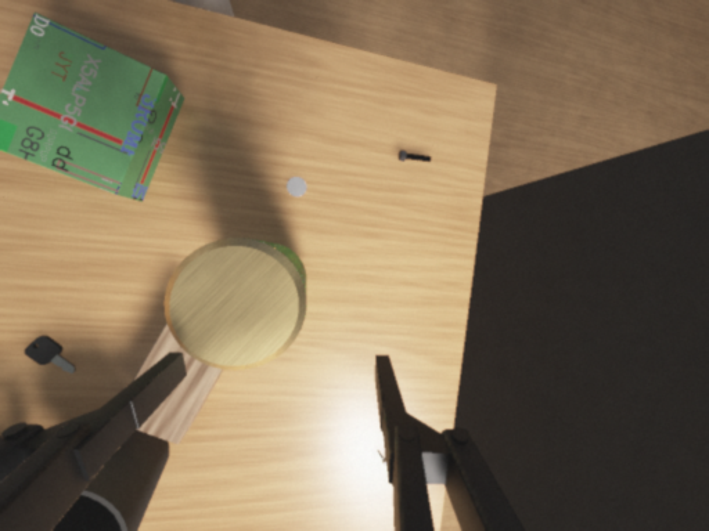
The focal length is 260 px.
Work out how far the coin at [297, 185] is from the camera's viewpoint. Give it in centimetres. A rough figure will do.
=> 24 cm
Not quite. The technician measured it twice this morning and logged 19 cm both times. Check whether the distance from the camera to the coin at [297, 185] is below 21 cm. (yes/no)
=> yes
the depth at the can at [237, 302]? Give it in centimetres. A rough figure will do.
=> 10 cm
